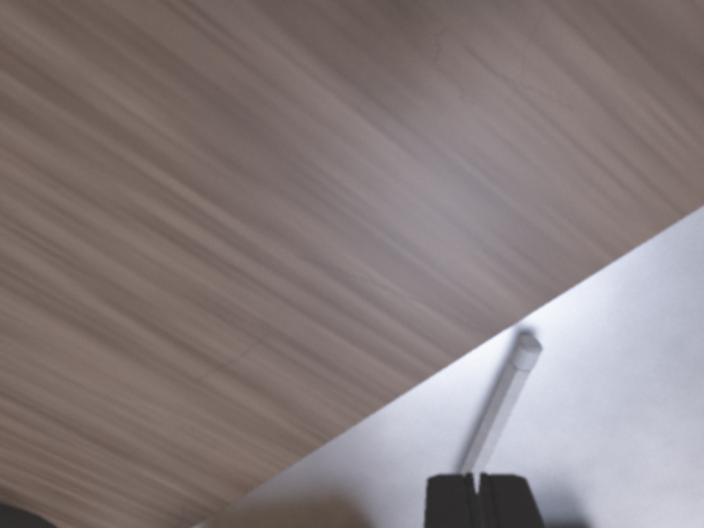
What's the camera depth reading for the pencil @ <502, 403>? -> 8.2 inches
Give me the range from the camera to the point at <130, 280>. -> 7.7 inches
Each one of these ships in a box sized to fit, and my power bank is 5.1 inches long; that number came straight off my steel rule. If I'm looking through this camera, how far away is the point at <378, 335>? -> 8 inches
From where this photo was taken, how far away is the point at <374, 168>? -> 6.8 inches
